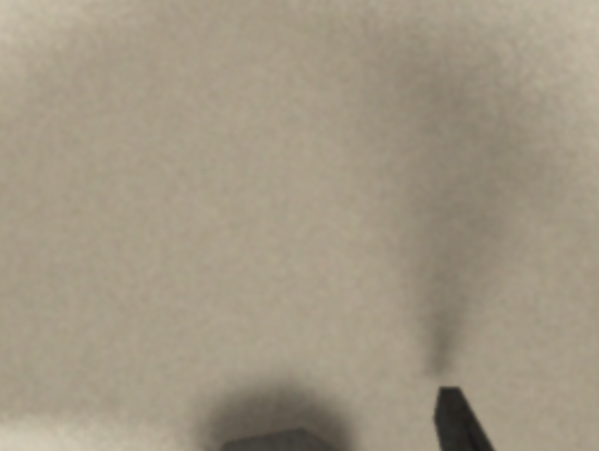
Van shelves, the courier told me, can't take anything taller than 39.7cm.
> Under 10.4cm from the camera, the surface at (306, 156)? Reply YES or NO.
NO.
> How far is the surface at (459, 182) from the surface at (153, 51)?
3.9cm.
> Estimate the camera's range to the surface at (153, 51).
11.9cm.
